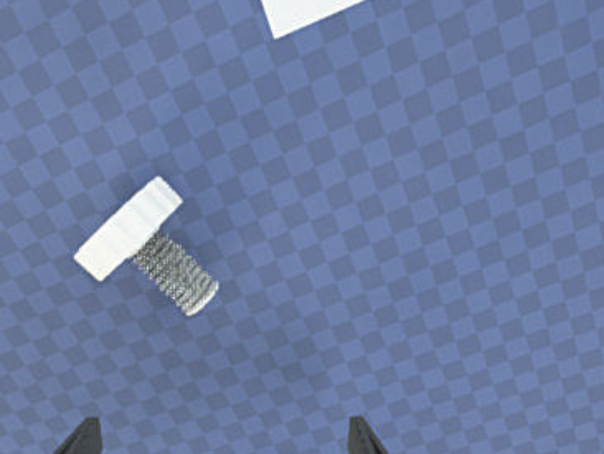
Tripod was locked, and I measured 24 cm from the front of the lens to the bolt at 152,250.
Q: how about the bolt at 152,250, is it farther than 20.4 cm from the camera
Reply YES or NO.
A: YES
